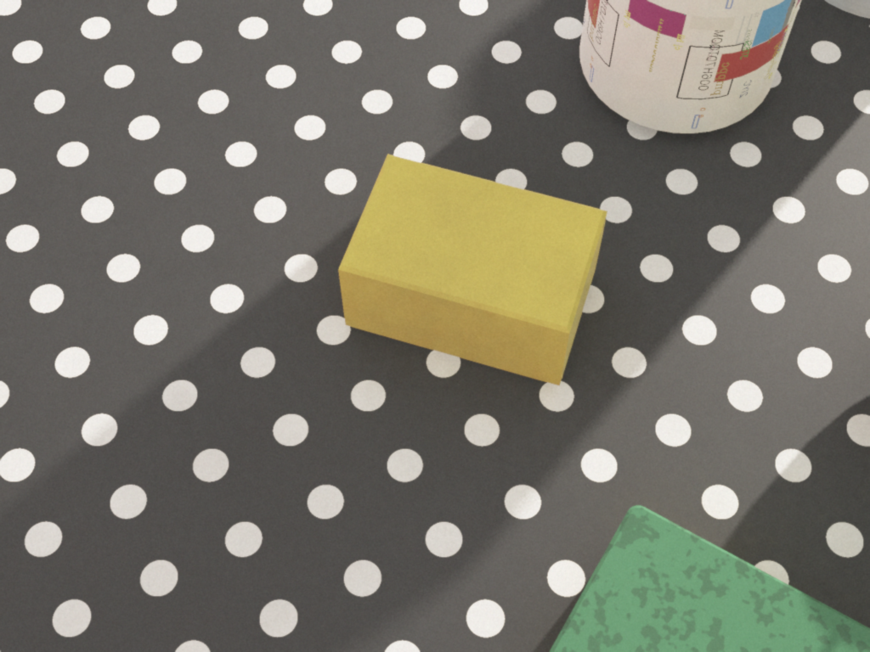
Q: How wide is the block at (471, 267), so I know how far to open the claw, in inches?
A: 2.6
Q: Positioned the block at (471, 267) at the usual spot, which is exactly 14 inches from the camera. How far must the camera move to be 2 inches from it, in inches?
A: 12
